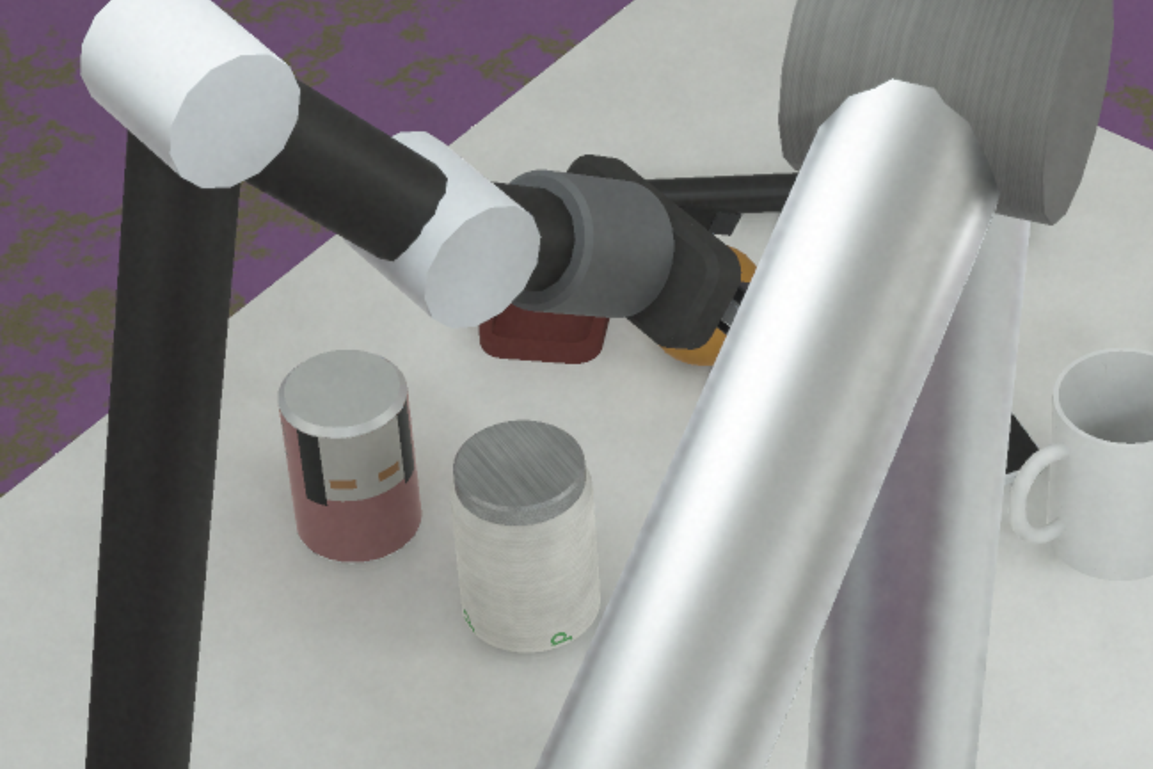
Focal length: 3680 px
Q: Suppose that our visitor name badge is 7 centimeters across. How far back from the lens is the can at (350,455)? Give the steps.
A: Real size ≈ 7.2 cm
Edges: (288, 465), (413, 447)
Apparent size = √((413 - 288)² + (465 - 447)²) = 126 px
Depth = focal length × real size / apparent size = 3680 × 7.2 / 126 = 210.3 cm
